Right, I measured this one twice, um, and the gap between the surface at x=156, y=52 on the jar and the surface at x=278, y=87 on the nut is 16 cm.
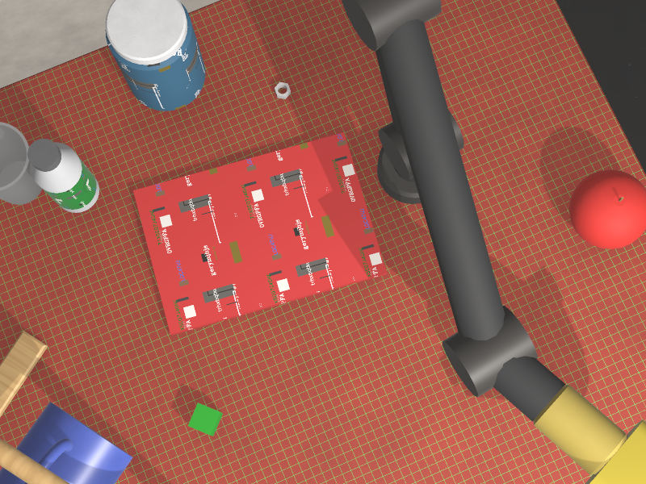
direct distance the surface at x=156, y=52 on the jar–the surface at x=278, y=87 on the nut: 16 cm
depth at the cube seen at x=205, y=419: 94.5 cm
